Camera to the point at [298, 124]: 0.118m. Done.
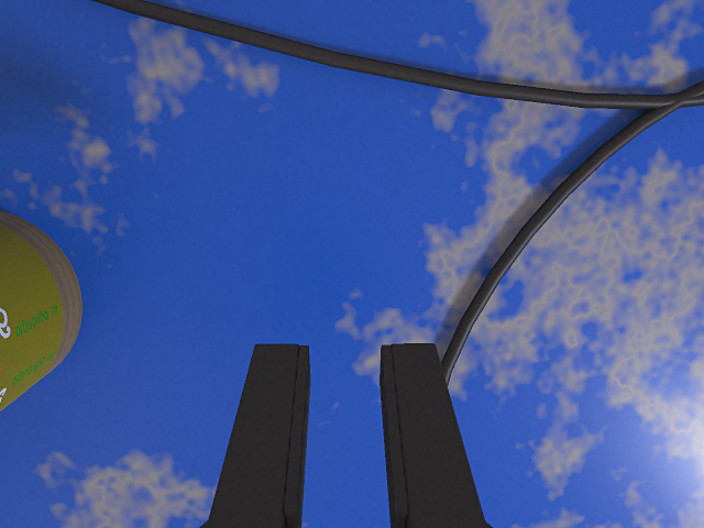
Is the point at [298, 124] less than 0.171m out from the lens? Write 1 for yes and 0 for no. 1
